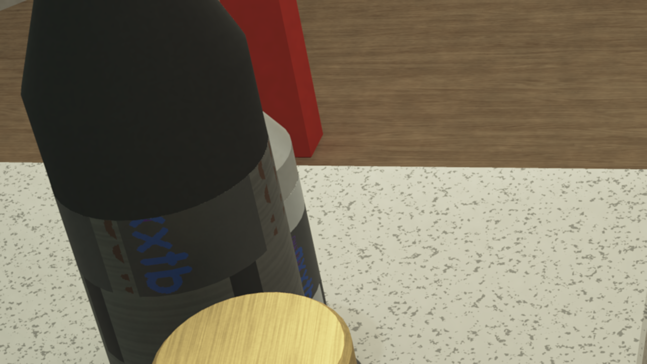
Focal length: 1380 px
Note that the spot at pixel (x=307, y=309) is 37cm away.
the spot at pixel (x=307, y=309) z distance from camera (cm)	37
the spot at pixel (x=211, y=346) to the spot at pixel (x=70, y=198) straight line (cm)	8
